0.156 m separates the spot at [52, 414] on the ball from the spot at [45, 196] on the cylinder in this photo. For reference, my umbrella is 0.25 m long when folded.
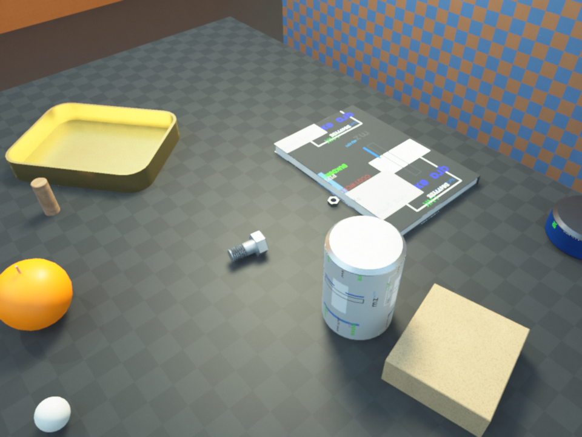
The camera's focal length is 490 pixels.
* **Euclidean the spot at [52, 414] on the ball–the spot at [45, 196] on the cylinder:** 0.156 m.
